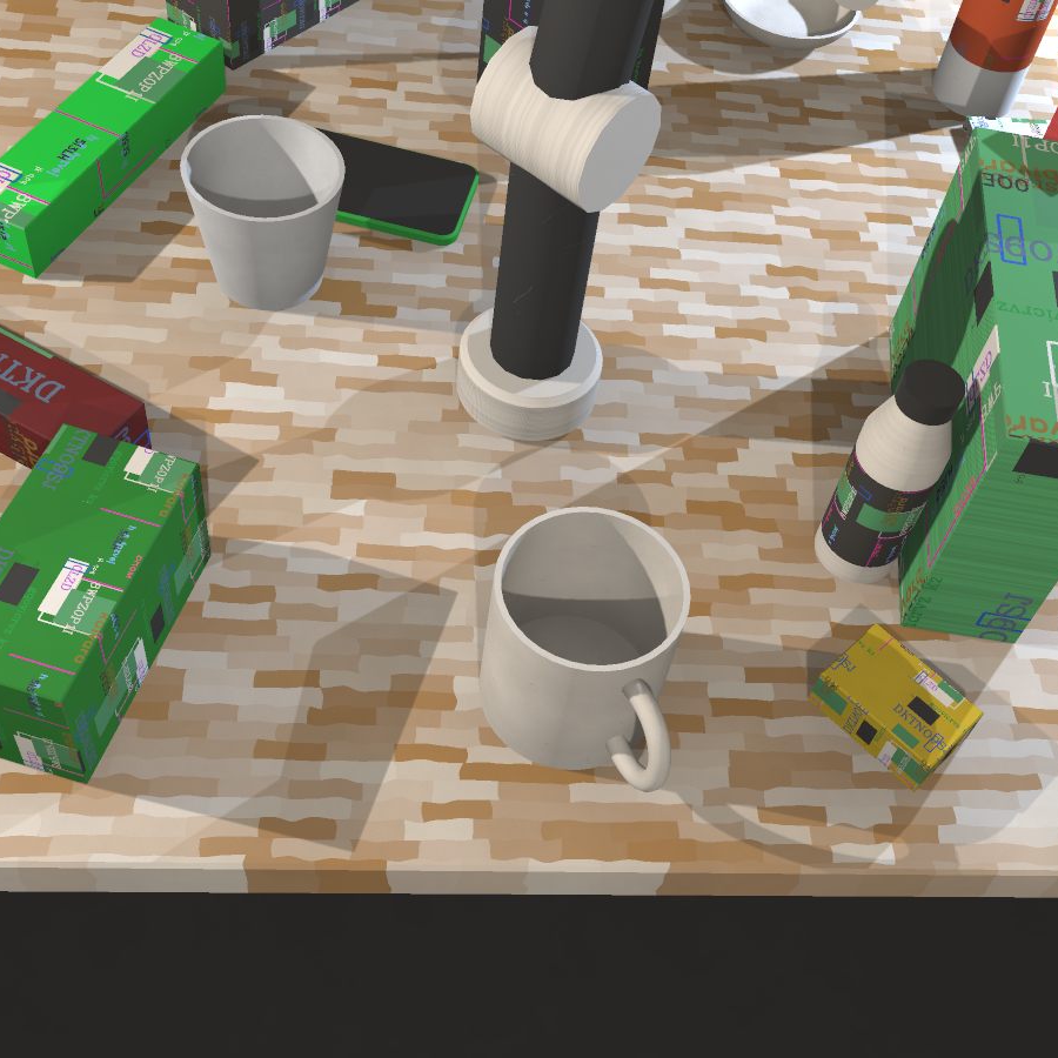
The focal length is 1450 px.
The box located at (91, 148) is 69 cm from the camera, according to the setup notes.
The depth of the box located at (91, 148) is 69 cm.
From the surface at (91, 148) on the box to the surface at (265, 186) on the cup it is 8.4 cm.
